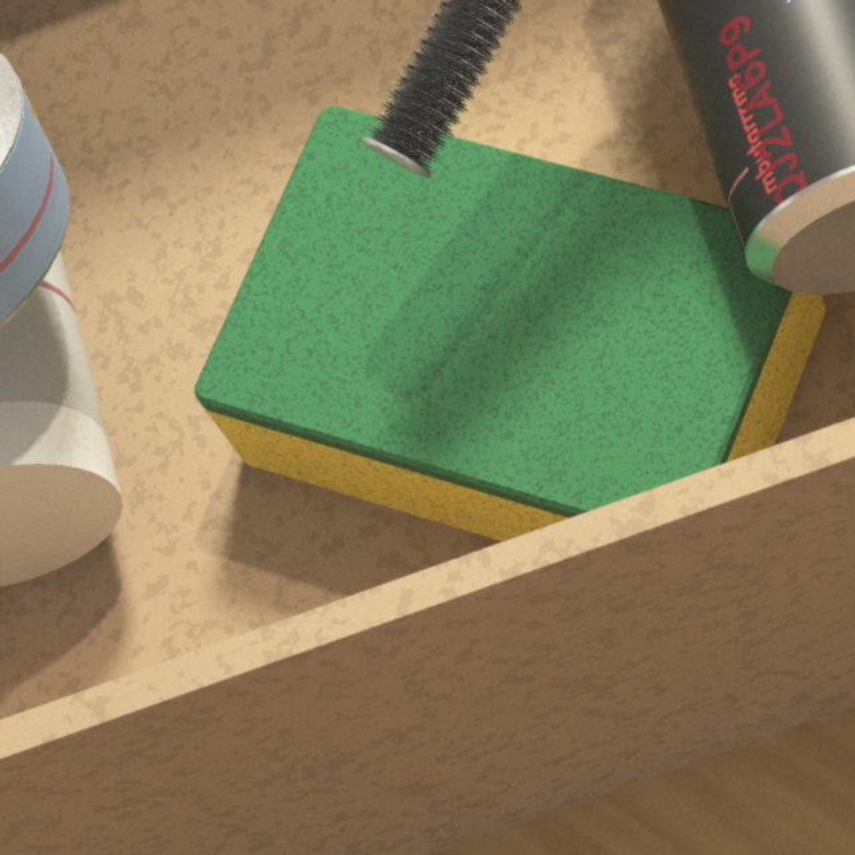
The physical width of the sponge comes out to 8 centimeters.
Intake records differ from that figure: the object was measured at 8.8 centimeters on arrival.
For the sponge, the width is 8.8 centimeters.
